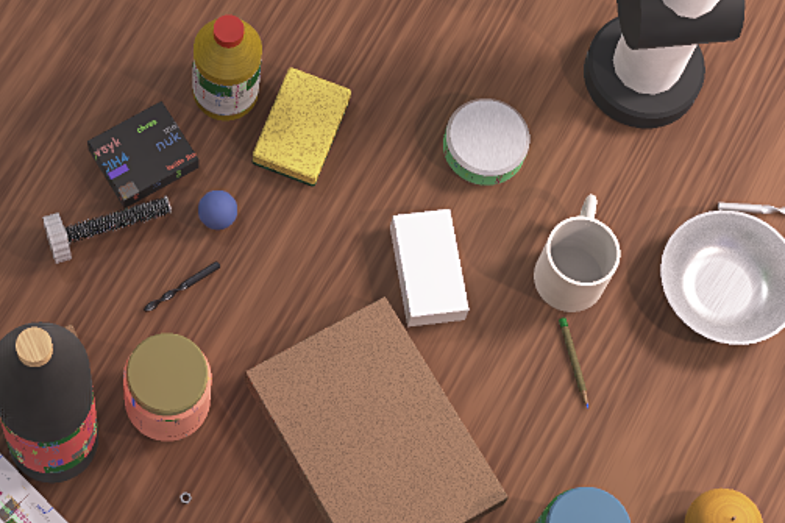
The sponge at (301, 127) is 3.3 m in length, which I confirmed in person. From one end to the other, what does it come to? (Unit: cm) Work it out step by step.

3.3 m can't be right, so I'll go by the picture.
Distance ≈ 217.2 cm
Edge pixels: (282, 174), (320, 78)
Size in the image = √((320 − 282)² + (174 − 78)²) = 103 px
Focal length ≈ 2130 px
Actual size = distance × size in the image / focal length = 217.2 × 103 / 2130 = 10.5 cm
